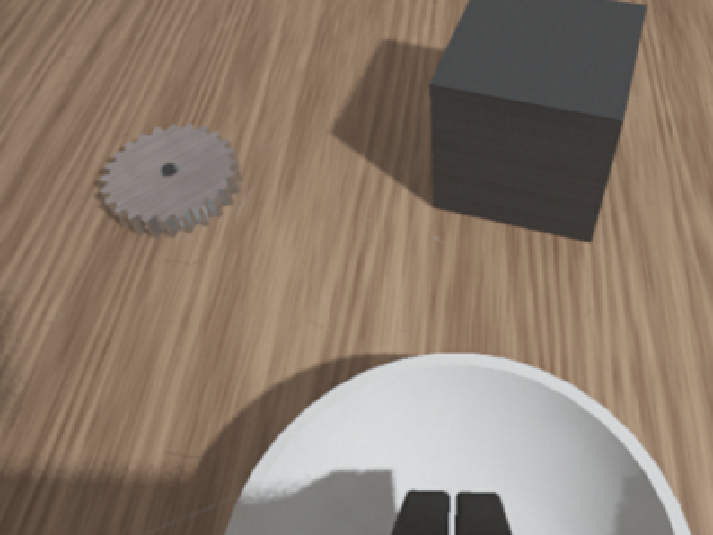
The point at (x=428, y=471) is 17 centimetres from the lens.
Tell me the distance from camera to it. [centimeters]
17 centimetres
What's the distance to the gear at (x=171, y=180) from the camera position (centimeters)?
23.2 centimetres
